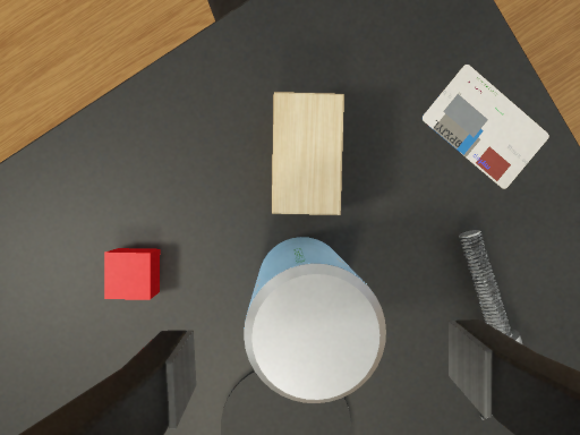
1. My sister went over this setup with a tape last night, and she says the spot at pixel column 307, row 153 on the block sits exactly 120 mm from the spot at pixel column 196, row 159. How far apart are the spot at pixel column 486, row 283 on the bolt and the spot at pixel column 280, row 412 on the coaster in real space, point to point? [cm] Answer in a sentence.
It comes to 22.4 cm.
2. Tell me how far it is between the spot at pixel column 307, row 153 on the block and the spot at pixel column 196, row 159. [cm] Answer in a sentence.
It comes to 12 cm.
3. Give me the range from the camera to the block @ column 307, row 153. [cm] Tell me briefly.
27.8 cm.
